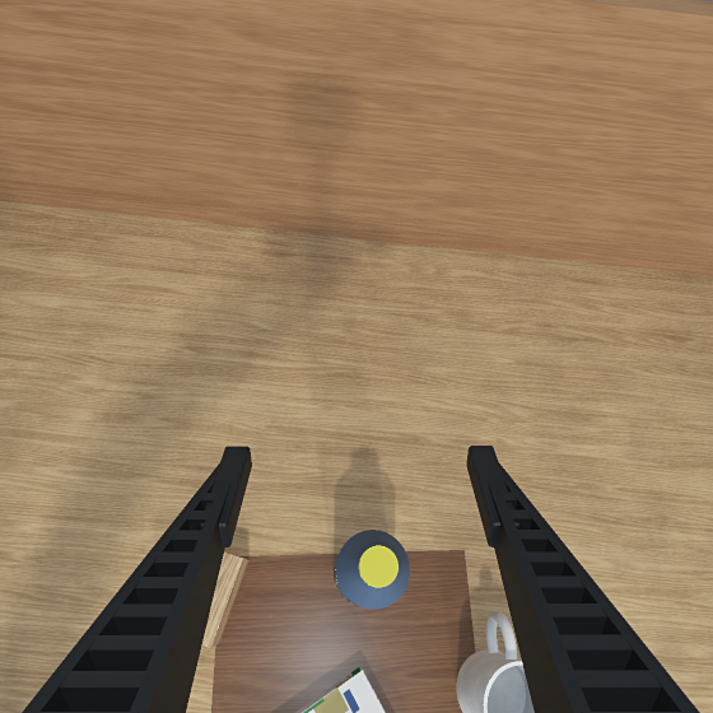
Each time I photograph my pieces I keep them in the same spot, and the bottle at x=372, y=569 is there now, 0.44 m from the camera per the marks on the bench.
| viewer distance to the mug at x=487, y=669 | 0.501 m |
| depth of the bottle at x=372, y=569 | 0.44 m |
